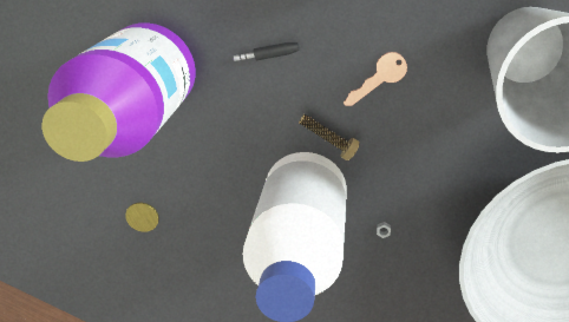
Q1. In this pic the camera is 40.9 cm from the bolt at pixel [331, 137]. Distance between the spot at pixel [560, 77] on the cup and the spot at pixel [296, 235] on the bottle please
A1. 18.9 cm

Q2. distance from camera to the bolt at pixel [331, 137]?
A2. It's 40.9 cm.

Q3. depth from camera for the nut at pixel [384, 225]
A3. 43.6 cm.

